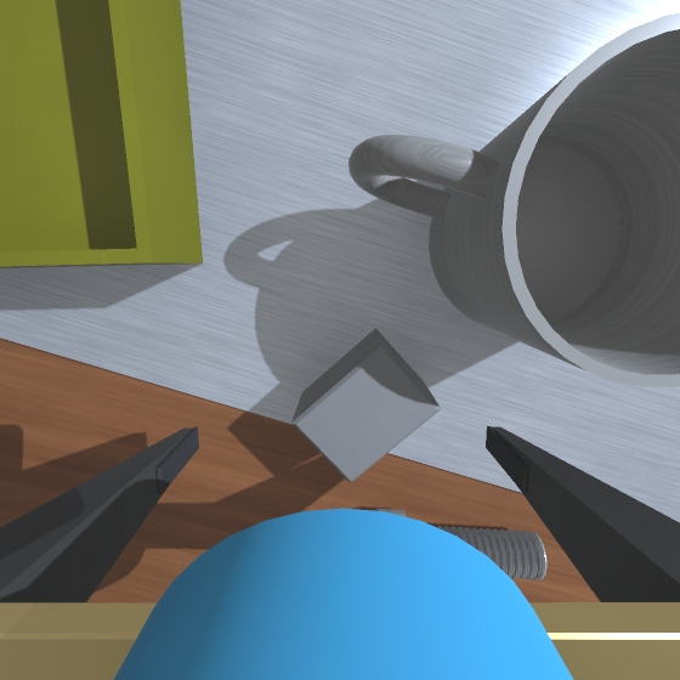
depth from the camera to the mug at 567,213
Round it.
16 cm
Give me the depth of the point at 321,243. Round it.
17 cm
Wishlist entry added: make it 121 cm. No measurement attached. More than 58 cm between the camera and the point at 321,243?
no
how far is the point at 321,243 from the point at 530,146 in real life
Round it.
10 cm
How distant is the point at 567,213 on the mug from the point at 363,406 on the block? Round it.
11 cm
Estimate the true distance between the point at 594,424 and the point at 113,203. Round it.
23 cm
